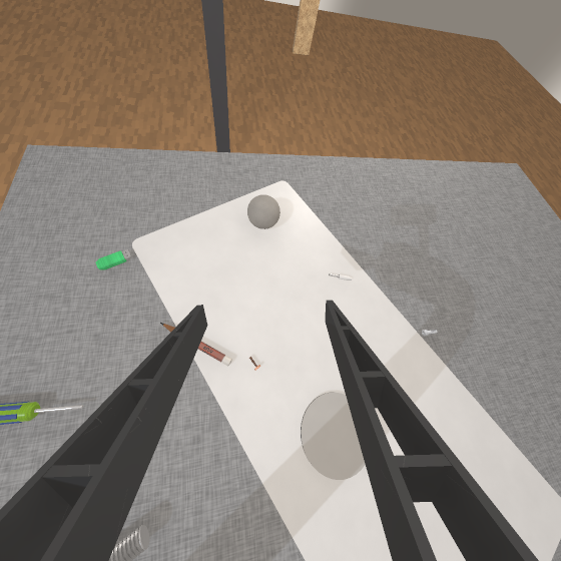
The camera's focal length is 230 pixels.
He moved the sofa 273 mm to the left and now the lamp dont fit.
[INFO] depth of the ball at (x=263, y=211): 367 mm
